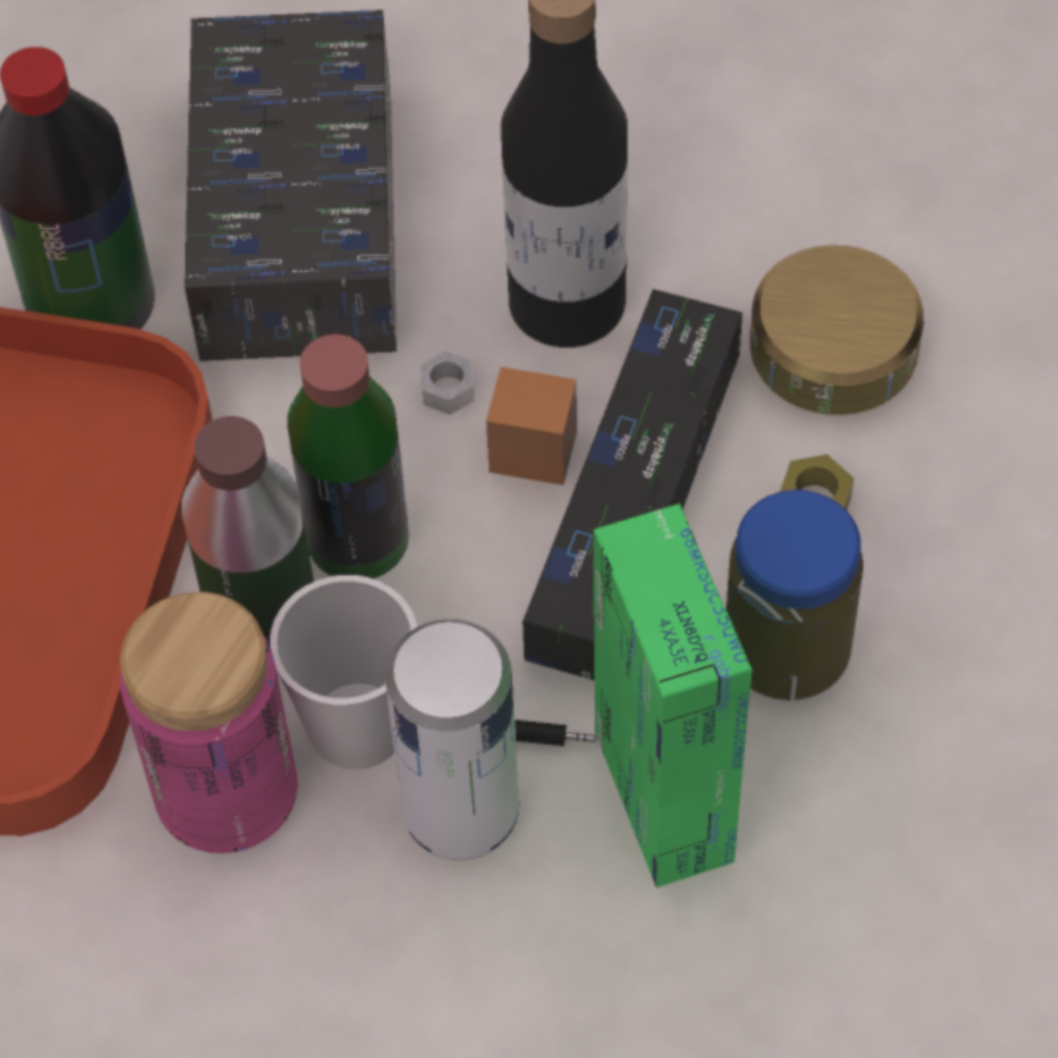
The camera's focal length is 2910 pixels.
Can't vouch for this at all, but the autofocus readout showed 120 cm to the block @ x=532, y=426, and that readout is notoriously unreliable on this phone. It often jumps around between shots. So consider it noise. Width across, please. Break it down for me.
Depth ≈ 138.9 cm
Edge pixels: (488, 418), (577, 433)
Span in pixels = √((577 - 488)² + (433 - 418)²) = 90 px
Actual span = depth · span in pixels / focal length = 138.9 · 90 / 2910 = 4.3 cm
